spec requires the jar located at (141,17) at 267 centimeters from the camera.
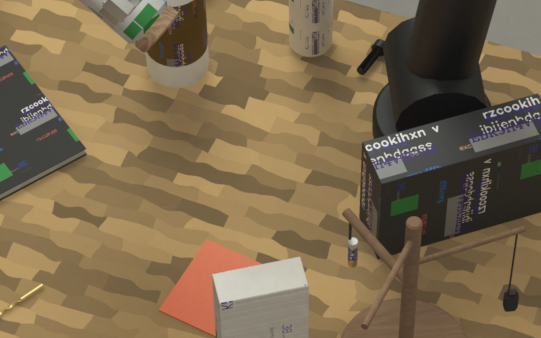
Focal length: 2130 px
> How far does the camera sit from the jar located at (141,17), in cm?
It's 227 centimeters away.
